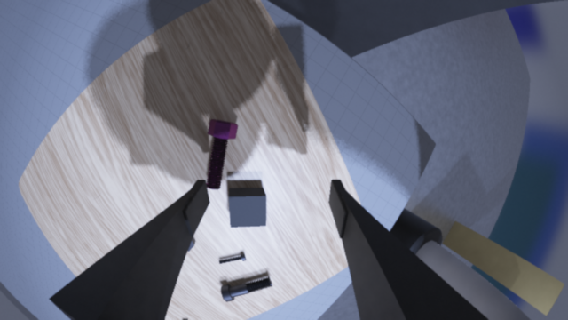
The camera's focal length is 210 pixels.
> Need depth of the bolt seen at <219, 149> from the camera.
The bolt seen at <219, 149> is at a depth of 147 millimeters.
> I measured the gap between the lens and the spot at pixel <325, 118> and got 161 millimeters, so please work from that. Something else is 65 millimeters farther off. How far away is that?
It works out to 226 millimeters.
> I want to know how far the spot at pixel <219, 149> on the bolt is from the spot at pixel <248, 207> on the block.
The spot at pixel <219, 149> on the bolt and the spot at pixel <248, 207> on the block are 44 millimeters apart.
